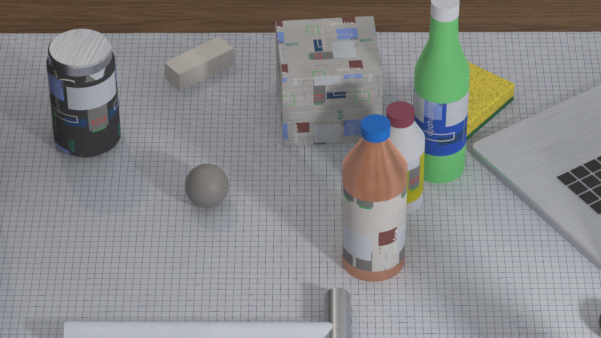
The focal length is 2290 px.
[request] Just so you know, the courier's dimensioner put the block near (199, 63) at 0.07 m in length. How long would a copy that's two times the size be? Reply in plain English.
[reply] It works out to 0.14 m.
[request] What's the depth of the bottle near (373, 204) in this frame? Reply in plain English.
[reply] The bottle near (373, 204) is at a depth of 1.91 m.
